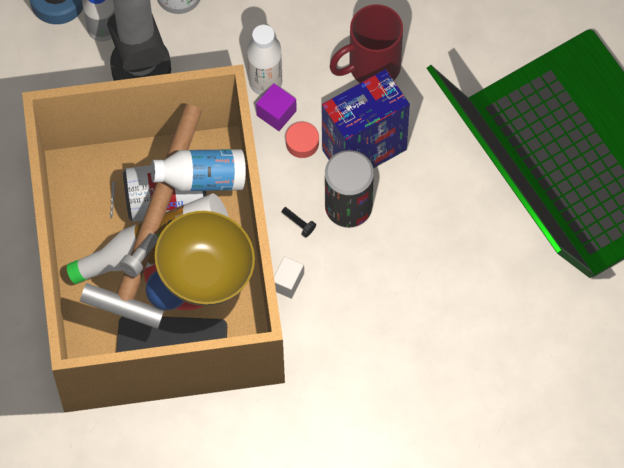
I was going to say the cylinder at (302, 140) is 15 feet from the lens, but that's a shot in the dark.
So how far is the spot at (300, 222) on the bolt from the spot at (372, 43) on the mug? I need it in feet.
1 foot
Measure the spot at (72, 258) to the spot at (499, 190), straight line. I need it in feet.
2 feet
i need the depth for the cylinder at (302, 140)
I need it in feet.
12 feet
